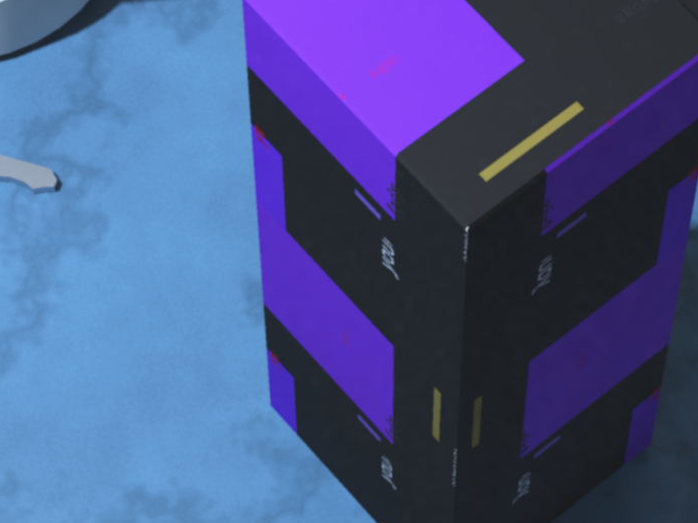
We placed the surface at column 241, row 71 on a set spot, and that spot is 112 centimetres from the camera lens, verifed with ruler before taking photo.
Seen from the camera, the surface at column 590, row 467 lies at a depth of 103 centimetres.
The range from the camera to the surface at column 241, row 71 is 112 centimetres.
